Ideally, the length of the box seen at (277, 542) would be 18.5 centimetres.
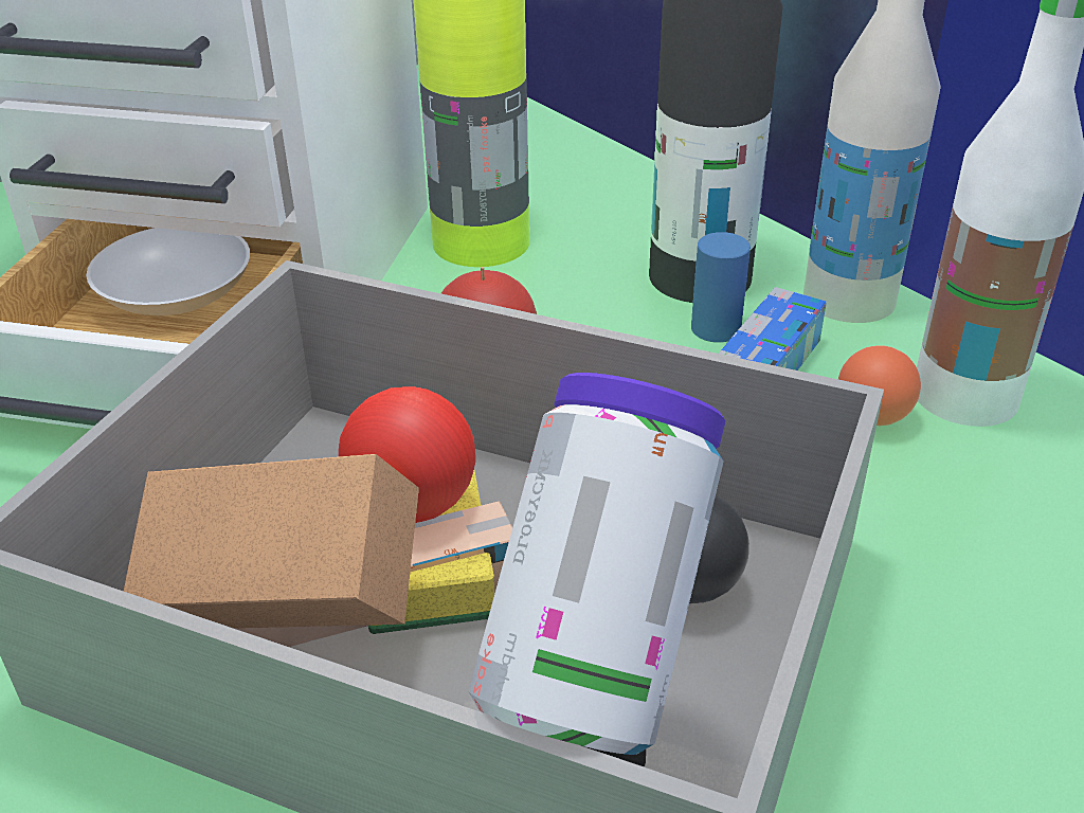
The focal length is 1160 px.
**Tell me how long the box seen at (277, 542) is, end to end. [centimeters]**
15

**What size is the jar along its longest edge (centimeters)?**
15

